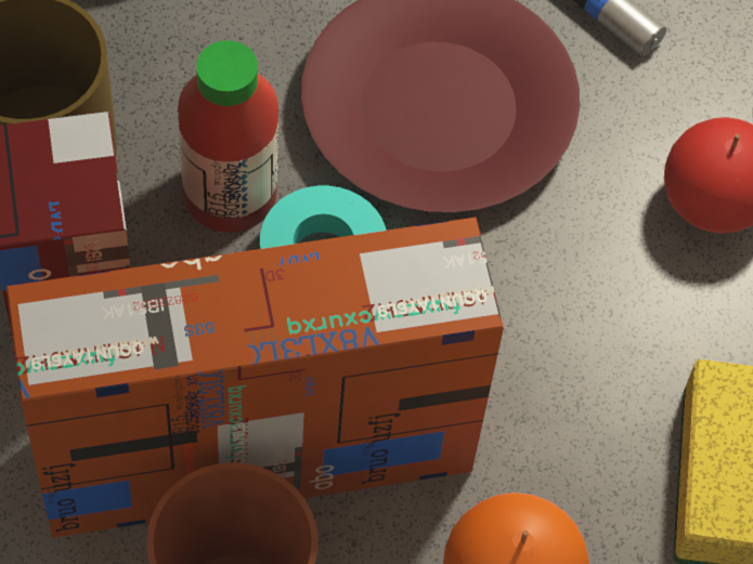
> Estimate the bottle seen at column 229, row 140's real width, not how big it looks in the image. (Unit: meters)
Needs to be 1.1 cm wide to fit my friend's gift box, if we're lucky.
~0.05 m
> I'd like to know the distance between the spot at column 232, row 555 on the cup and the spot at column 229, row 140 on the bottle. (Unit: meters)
~0.206 m
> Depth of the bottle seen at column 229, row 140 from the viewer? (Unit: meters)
~1.057 m
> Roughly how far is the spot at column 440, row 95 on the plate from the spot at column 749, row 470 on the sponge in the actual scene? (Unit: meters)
~0.277 m
